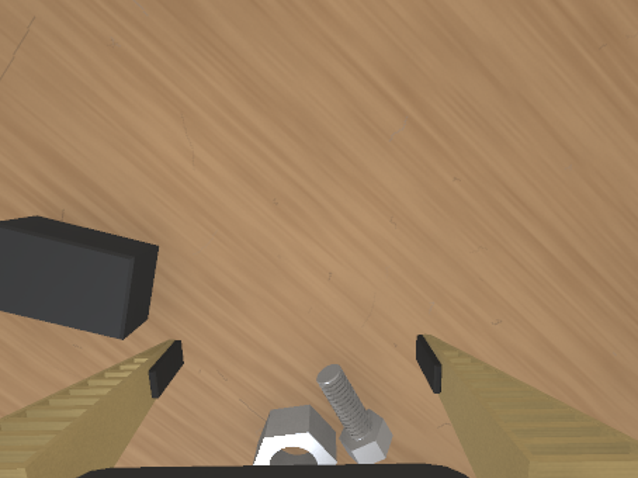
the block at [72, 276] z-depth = 11.9 cm
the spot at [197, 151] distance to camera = 13 cm
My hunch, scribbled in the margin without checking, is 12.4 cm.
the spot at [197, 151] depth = 13 cm
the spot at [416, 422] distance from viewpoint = 15.3 cm
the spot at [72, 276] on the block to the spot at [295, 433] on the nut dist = 10.5 cm
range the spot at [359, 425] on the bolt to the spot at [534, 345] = 8.3 cm
